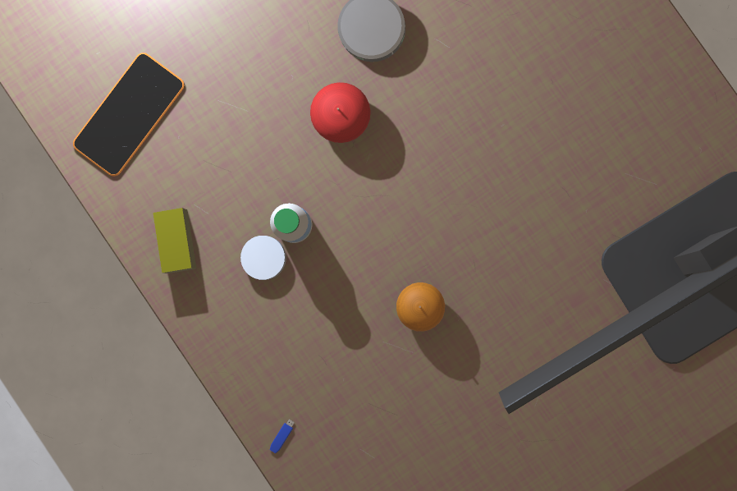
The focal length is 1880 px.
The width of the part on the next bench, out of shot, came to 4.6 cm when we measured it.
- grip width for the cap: 6 cm
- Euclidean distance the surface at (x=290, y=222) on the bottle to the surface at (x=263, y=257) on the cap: 10 cm
